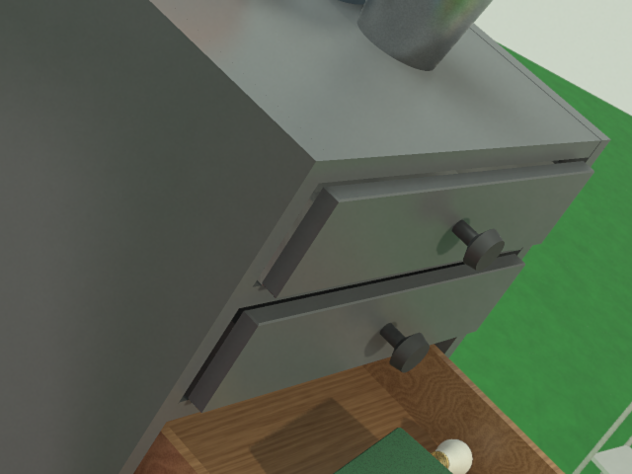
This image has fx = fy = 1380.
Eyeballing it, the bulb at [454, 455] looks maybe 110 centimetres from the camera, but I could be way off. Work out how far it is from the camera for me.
The depth of the bulb at [454, 455] is 98 centimetres.
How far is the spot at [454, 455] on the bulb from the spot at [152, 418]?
The segment joining the spot at [454, 455] on the bulb and the spot at [152, 418] has a length of 30.2 centimetres.
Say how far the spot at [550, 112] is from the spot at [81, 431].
The 3D distance between the spot at [550, 112] and the spot at [81, 431] comes to 38.5 centimetres.
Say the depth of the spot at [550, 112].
The spot at [550, 112] has a depth from the camera of 94.1 centimetres.
